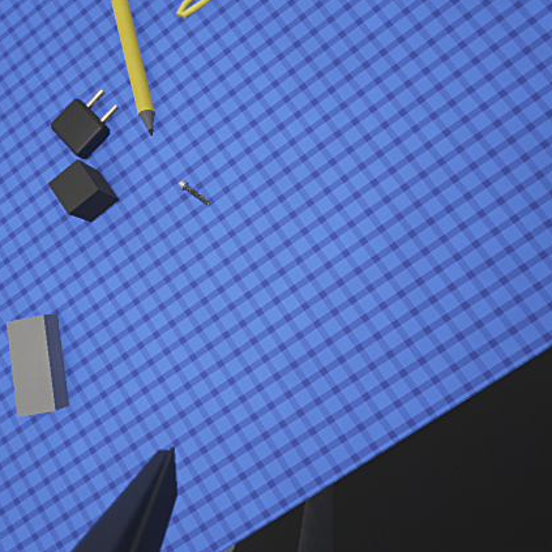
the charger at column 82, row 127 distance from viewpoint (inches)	13.1
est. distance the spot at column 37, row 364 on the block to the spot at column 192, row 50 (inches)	11.2
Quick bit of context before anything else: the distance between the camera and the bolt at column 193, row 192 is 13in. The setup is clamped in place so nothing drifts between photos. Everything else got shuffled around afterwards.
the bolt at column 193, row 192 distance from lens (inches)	13
